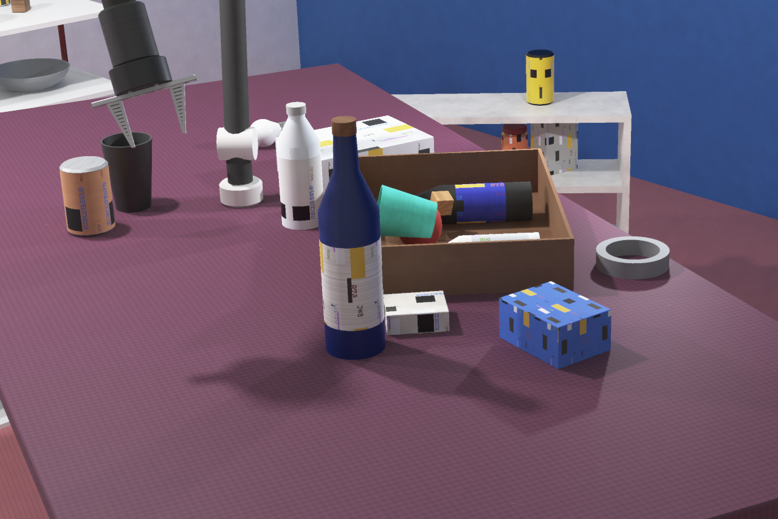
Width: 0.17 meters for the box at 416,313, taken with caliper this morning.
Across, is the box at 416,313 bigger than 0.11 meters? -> yes
